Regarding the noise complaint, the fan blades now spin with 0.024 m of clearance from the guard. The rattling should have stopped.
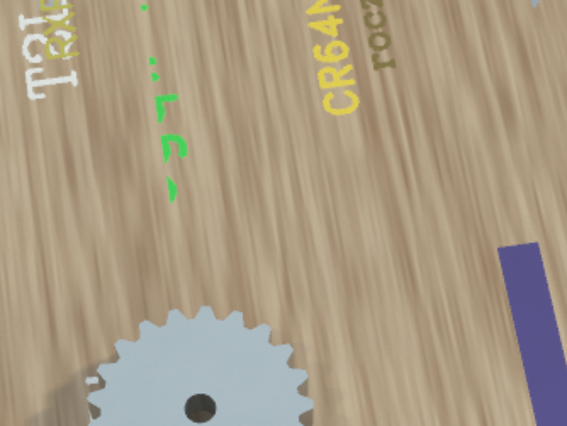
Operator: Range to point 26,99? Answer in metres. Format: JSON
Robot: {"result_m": 0.587}
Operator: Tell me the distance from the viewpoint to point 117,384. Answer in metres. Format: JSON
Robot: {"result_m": 0.539}
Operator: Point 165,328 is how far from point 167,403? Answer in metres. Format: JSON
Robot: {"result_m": 0.019}
